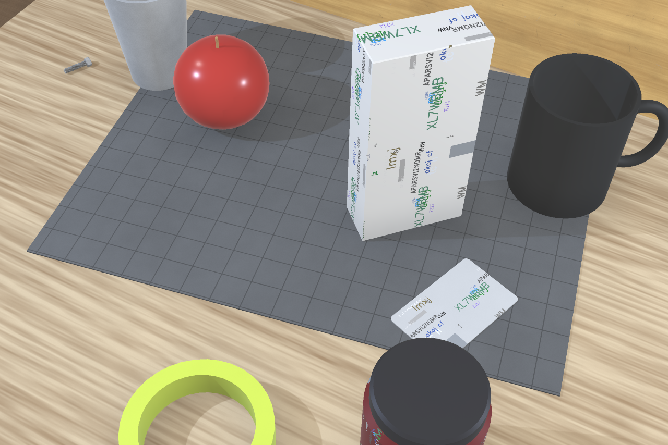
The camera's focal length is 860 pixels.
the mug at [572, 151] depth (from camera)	64.7 cm.
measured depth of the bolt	81.7 cm.
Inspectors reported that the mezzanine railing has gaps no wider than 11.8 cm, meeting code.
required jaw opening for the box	9.3 cm.
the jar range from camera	48.1 cm.
